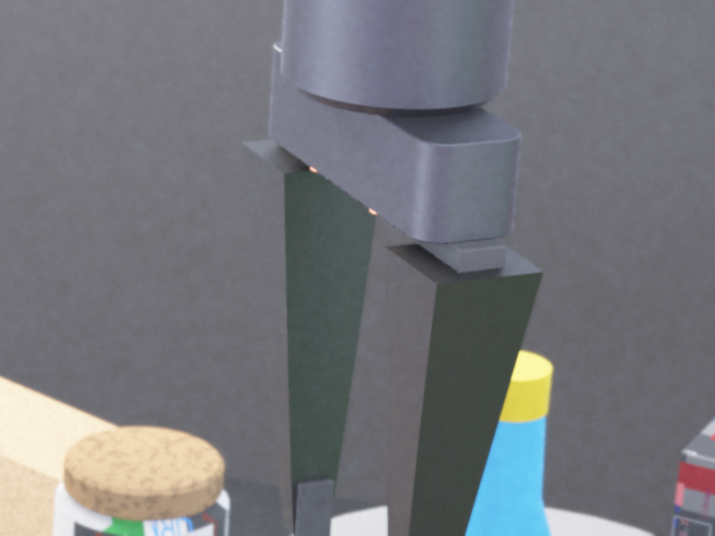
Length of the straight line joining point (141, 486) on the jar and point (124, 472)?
16 mm

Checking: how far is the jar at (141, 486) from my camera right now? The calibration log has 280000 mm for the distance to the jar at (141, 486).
About 1280 mm, going by the photo. Is 280000 mm a typo?

